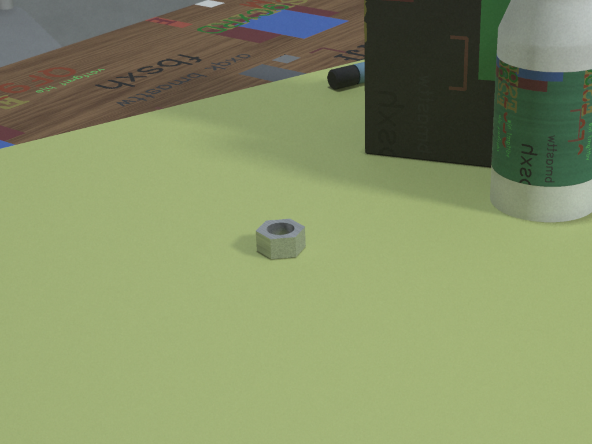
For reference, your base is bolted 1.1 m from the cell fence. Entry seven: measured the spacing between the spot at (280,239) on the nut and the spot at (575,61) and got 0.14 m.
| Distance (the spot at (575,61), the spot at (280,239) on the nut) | 0.14 m |
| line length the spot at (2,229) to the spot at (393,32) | 0.203 m |
